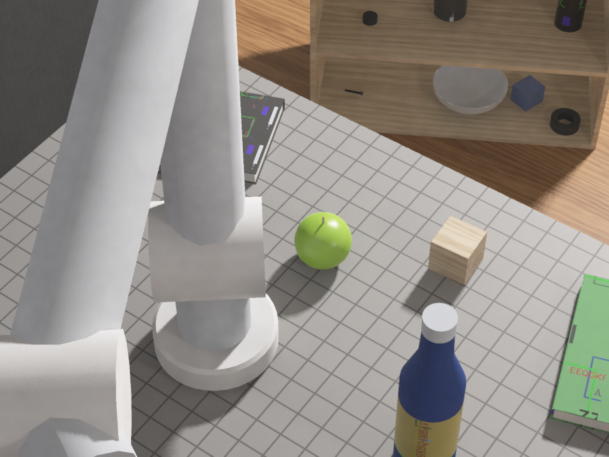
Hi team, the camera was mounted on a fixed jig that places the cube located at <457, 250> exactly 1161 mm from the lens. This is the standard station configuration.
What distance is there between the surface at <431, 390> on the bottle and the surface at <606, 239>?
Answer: 1076 mm.
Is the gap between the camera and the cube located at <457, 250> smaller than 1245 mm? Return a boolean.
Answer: True
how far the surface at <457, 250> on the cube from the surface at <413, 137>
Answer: 964 mm.
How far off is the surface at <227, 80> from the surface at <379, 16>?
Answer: 1143 mm.
